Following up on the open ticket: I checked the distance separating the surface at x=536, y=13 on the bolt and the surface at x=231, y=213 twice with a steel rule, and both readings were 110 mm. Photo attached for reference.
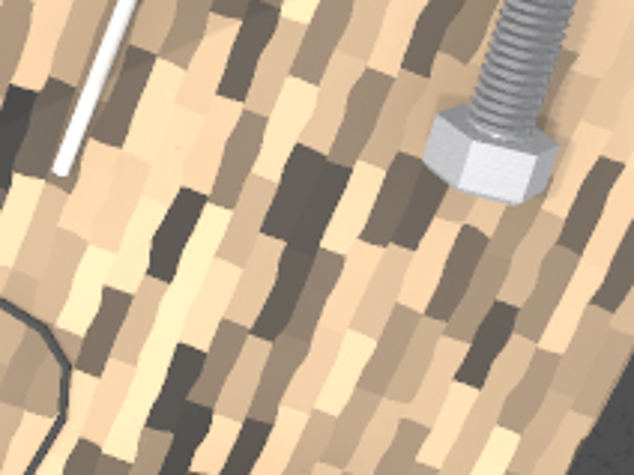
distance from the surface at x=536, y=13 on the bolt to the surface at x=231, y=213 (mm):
110
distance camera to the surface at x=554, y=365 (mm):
461
